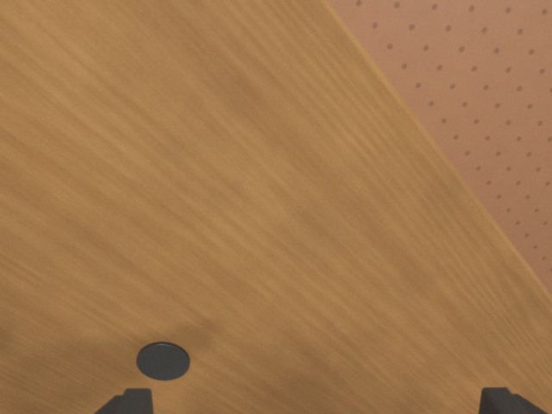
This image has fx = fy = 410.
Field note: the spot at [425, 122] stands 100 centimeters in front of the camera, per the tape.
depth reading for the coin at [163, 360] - 19.7 centimeters.
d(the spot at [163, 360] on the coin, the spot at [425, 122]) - 95 centimeters.
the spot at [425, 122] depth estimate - 100 centimeters.
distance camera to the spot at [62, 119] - 14 centimeters.
